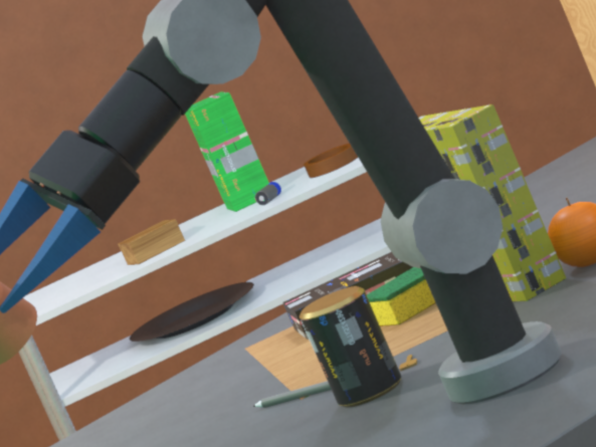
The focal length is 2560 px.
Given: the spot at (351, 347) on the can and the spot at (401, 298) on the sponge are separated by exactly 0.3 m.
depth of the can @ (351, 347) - 2.6 m.
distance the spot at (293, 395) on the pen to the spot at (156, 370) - 3 m.
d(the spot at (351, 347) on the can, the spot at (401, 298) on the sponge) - 0.3 m.
